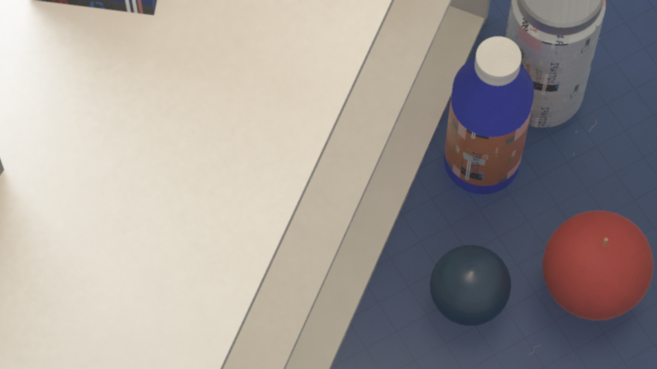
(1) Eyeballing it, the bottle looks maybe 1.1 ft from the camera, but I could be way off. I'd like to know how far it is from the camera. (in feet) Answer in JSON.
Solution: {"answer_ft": 4.4}
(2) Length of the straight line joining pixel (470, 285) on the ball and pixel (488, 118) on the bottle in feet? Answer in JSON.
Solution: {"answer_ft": 0.4}
